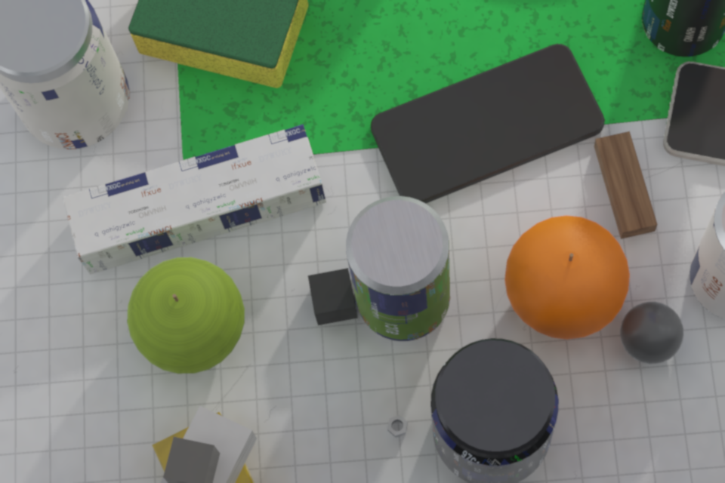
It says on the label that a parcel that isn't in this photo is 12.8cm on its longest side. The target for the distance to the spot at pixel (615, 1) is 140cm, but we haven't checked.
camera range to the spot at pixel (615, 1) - 118.1cm
